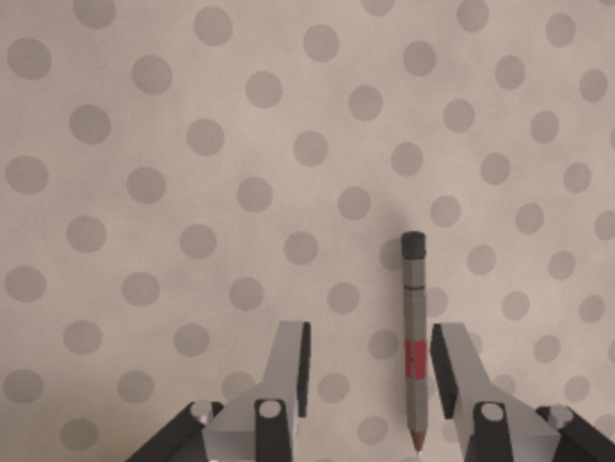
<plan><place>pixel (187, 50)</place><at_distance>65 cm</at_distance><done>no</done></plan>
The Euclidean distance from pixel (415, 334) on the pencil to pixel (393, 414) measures 3.8 cm.
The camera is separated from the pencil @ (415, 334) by 17.7 cm.
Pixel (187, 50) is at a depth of 15.7 cm.
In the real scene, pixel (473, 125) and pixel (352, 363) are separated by 10.2 cm, point to point.
